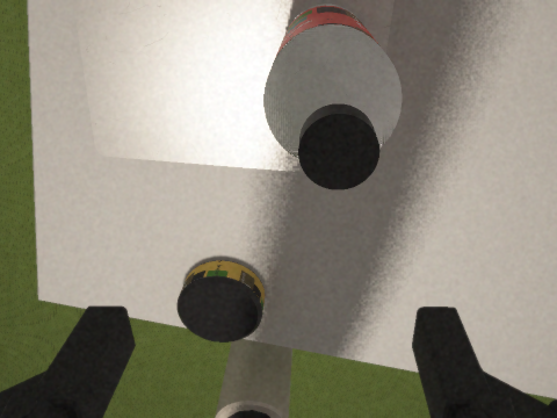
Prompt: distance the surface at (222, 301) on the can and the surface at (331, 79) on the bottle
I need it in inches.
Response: 12

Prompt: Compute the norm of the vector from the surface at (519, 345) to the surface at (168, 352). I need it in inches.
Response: 55.1

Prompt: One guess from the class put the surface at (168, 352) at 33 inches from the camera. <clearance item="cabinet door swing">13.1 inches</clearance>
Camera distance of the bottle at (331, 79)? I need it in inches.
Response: 7.4

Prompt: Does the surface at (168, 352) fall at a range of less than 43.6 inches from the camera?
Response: No.

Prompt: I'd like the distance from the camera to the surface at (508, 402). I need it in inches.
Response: 2.9

